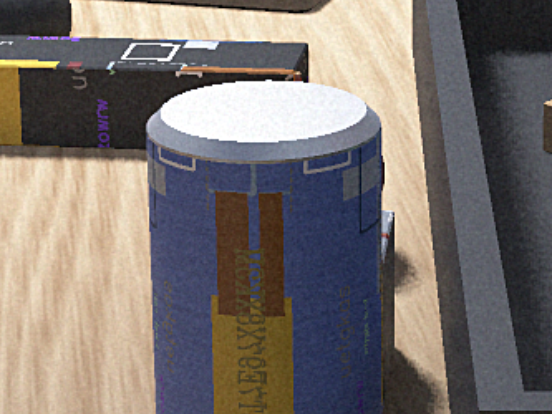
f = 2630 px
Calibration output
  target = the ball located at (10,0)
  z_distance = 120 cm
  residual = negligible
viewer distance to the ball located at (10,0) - 120 cm
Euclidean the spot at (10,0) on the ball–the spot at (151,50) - 9 cm
